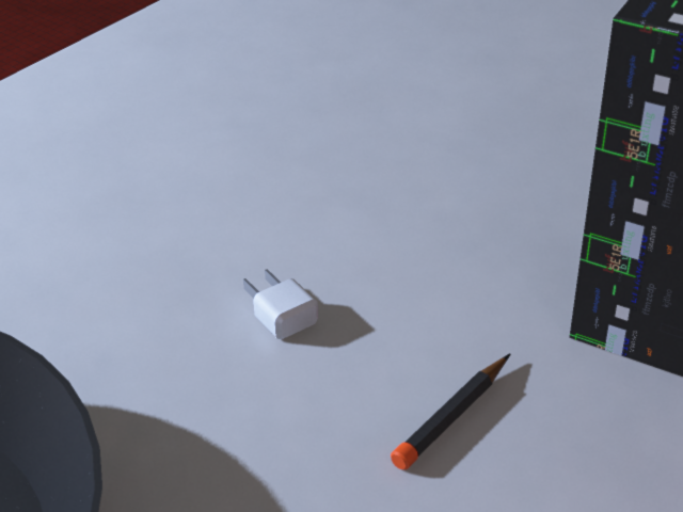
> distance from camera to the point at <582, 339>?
583 mm
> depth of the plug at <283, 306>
584 mm
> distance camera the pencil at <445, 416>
535 mm
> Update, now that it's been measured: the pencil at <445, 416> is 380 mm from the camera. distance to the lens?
380 mm
